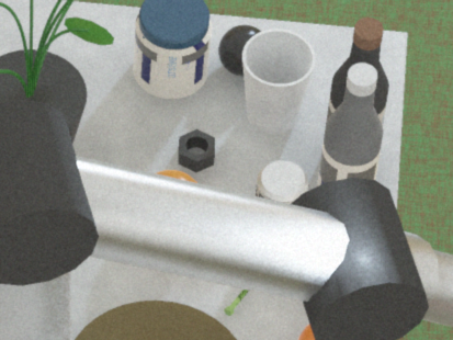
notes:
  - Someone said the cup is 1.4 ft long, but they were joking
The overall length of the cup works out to 0.4 ft.
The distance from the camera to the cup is 11.7 ft.
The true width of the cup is 0.2 ft.
